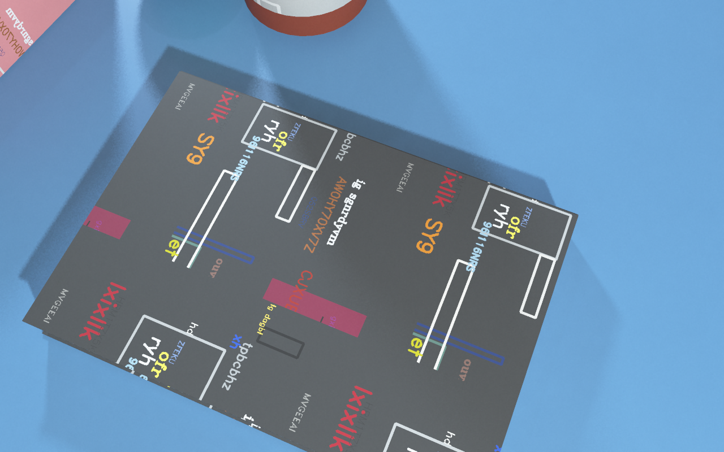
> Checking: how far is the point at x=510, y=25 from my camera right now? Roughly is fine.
37 cm
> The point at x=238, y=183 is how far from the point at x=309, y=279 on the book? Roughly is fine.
5 cm
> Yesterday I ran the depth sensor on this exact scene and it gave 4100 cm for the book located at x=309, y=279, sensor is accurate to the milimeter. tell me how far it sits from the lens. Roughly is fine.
About 29 cm, going by the photo. Is 4100 cm a typo?
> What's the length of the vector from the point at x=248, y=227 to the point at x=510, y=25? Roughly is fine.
18 cm
